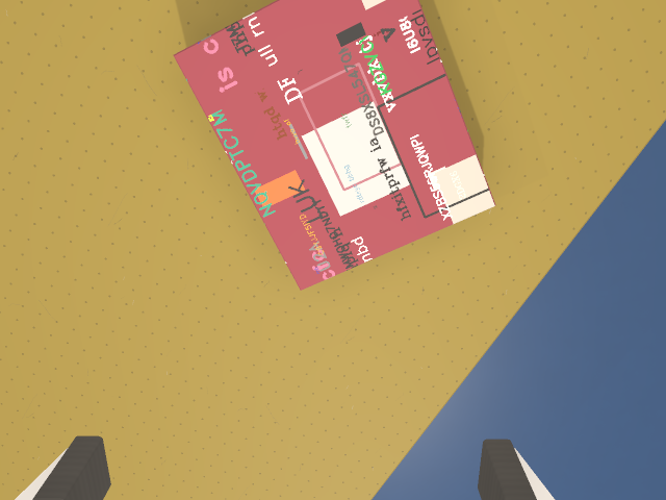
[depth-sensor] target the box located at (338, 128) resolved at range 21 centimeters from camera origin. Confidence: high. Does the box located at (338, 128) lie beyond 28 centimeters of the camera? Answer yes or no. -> No.
